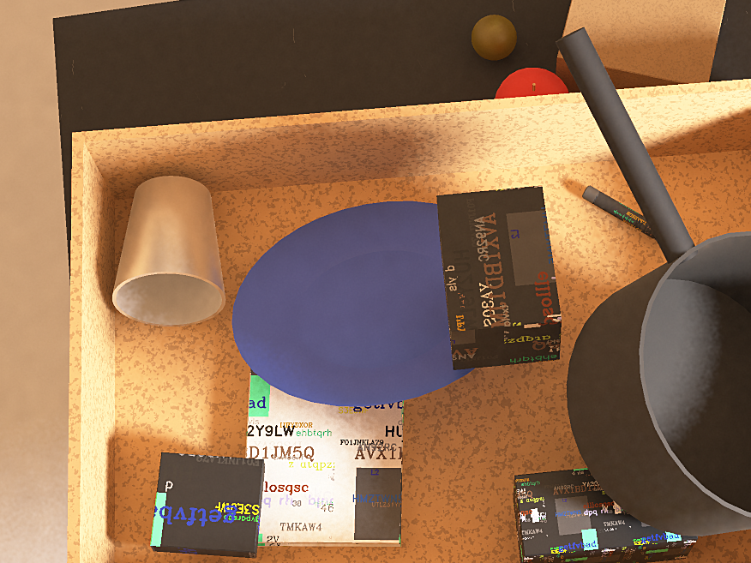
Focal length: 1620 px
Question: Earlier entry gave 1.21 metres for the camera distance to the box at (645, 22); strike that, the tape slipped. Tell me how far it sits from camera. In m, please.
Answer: about 1.36 metres

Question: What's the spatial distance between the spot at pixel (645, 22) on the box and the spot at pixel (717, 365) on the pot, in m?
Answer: about 0.32 metres

